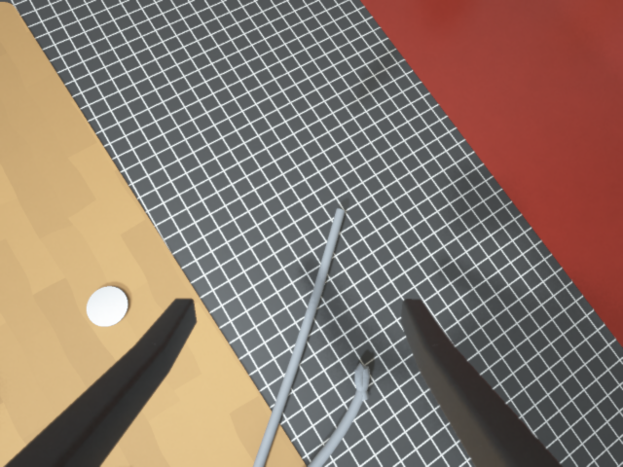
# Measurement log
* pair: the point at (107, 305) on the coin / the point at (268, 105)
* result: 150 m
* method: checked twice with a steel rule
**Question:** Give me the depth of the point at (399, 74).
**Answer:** 232 mm

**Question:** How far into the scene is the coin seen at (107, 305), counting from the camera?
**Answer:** 183 mm

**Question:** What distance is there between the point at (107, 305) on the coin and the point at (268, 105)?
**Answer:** Roughly 150 mm. The 150 m figure must have the wrong number or unit.

